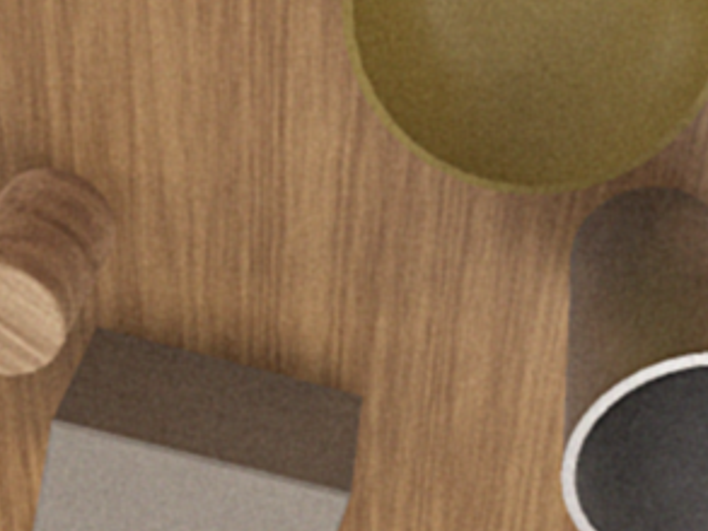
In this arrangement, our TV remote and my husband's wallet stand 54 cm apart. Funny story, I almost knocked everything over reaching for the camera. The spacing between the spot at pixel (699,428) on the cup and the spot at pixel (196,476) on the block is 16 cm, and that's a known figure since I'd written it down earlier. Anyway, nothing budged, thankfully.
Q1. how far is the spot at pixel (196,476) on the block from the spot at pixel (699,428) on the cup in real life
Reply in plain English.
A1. The answer is 16 cm.

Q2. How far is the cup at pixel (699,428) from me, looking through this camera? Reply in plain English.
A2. 35.2 cm.

